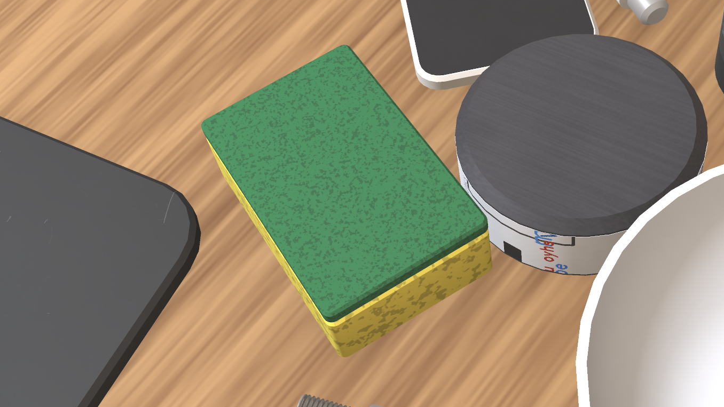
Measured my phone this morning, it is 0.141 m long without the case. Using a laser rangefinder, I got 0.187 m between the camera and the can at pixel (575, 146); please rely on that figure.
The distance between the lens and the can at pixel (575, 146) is 0.187 m.
